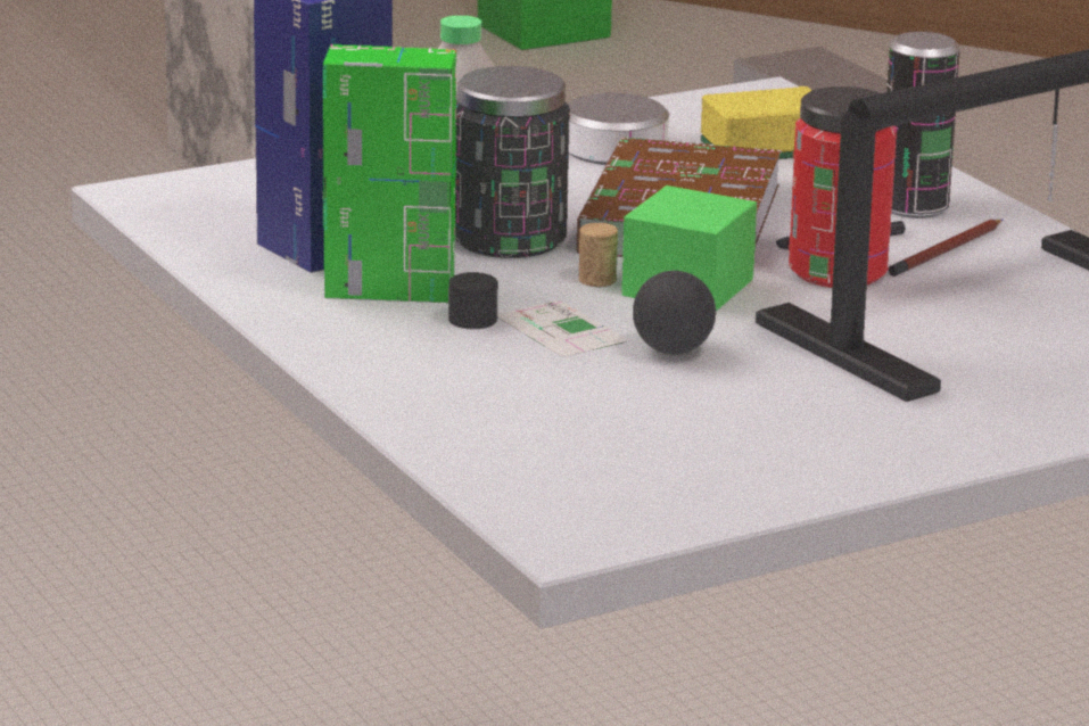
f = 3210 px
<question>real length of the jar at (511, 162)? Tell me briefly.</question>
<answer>0.5 ft.</answer>
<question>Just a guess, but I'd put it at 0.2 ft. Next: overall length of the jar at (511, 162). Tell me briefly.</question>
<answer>My estimate is 0.5 ft.</answer>
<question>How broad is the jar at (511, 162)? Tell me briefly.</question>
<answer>I'd say 0.3 ft.</answer>
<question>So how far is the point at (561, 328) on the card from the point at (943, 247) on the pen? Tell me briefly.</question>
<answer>Roughly 1 ft in a straight line.</answer>
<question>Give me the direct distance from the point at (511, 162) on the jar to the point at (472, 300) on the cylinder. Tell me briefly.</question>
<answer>Approximately 0.5 ft.</answer>
